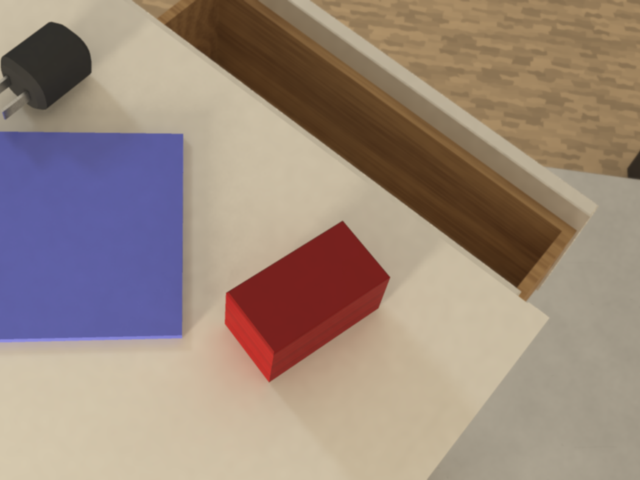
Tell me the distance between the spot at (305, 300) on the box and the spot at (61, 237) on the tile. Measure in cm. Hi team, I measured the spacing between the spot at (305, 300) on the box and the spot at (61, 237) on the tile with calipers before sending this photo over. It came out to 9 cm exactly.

It's 9 cm, as stated.

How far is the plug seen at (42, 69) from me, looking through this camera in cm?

It's 33.8 cm away.

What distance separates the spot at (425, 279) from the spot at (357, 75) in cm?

It comes to 23.7 cm.

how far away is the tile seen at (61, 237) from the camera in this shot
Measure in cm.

32.7 cm from the camera.

